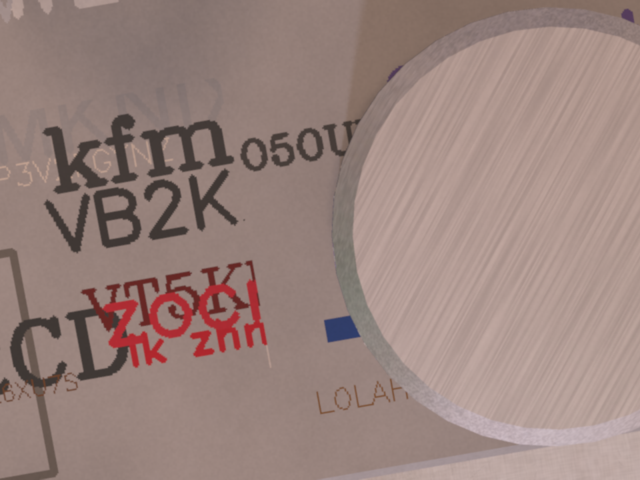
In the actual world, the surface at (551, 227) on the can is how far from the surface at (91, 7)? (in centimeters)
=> 10.9 centimetres
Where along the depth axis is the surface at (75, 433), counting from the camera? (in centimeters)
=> 33.5 centimetres
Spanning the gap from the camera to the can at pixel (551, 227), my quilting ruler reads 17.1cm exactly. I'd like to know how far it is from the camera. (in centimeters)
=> 17.1 centimetres
